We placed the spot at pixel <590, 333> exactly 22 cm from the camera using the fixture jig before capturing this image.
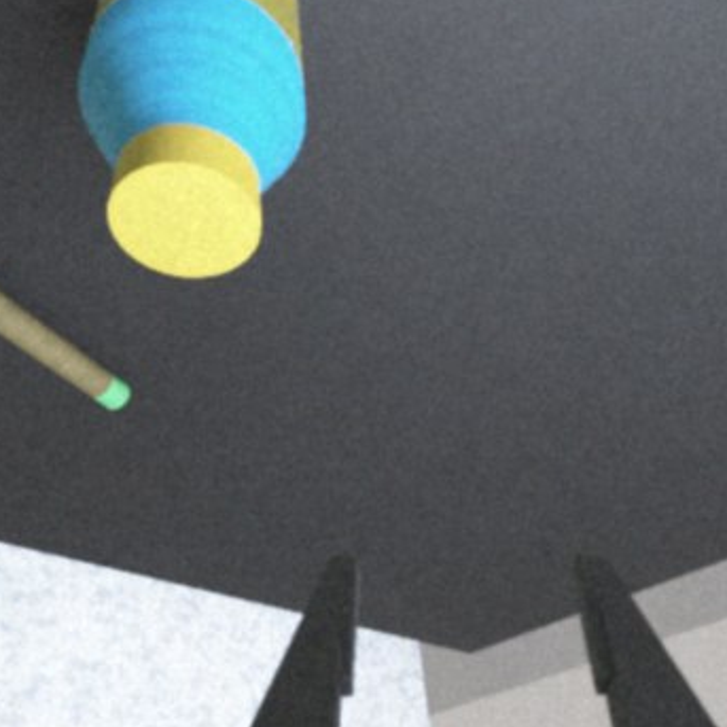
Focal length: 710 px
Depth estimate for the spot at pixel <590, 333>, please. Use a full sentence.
The z-distance from the camera to the spot at pixel <590, 333> is 22 cm.

